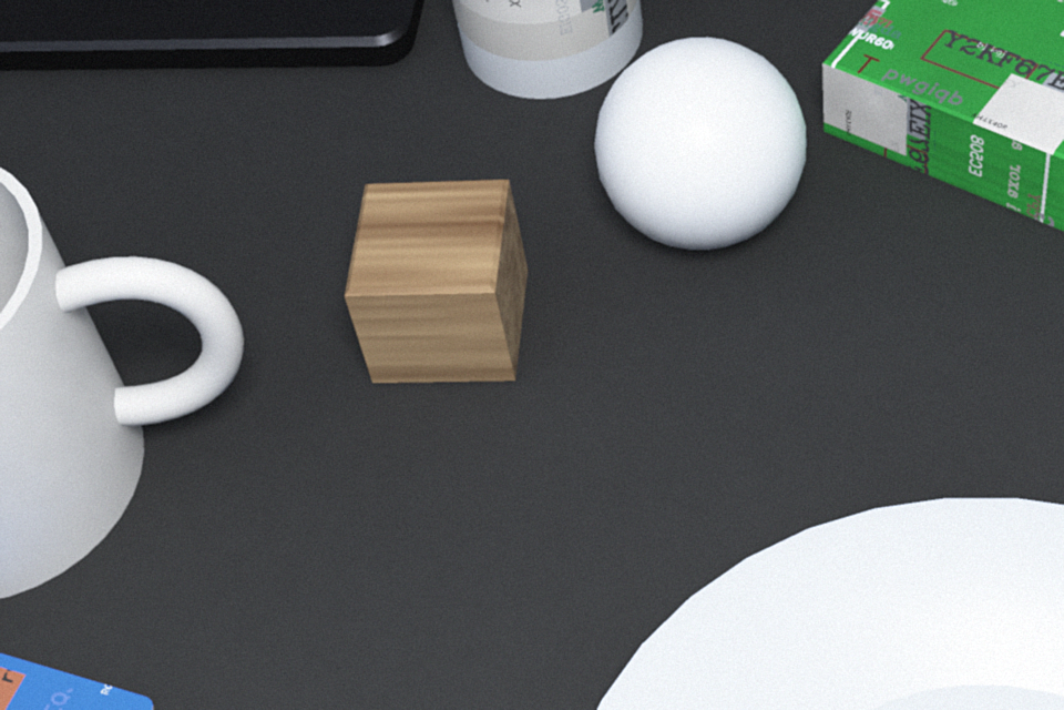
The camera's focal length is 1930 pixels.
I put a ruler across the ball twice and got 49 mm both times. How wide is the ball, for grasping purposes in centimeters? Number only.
4.9
